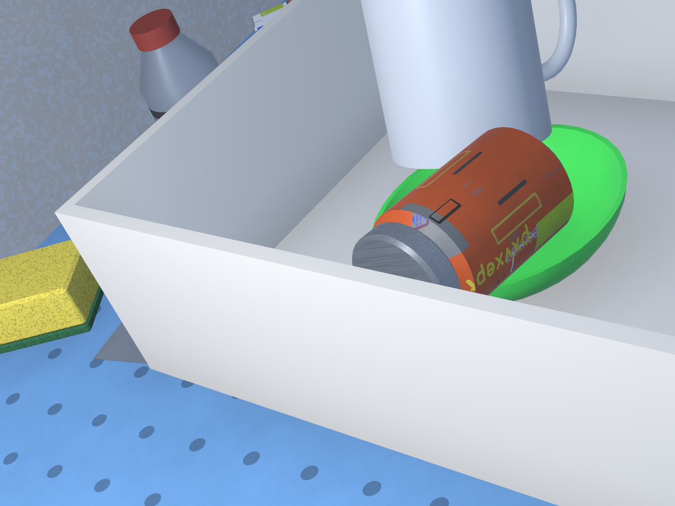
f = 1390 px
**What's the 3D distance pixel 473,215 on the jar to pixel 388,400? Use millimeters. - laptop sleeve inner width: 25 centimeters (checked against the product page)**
96

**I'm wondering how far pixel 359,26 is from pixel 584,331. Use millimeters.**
418

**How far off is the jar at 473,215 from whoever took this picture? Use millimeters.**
656

